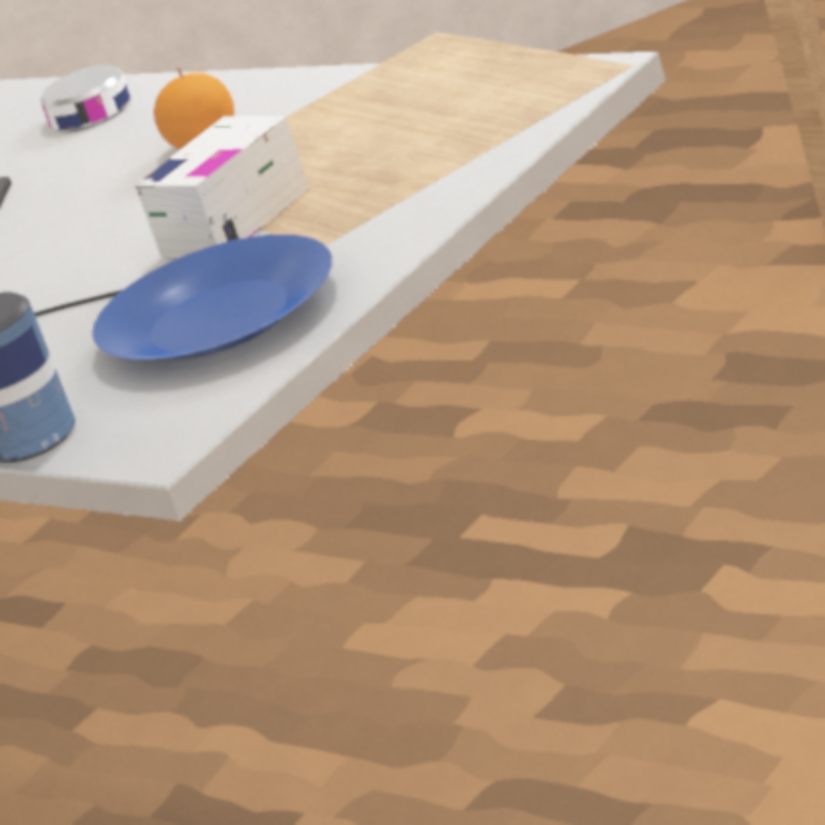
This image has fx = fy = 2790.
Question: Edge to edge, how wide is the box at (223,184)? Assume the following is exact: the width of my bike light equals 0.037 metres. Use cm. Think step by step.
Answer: Distance ~ 232.0 cm
Endpoints: (143, 210), (296, 154)
Size in the image = sqrt((296 - 143)**2 + (210 - 154)**2) = 163 px
Physical size = distance * size in the image / focal length = 232.0 * 163 / 2790 = 13.6 cm
